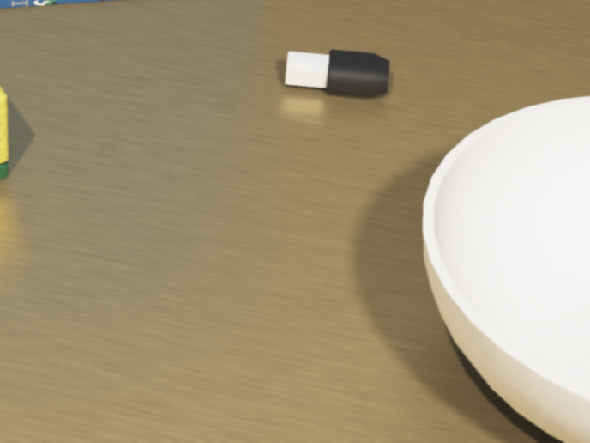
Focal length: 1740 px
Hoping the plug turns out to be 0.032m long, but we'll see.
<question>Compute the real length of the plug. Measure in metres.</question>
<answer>0.037</answer>
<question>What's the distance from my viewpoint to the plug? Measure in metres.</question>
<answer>0.626</answer>
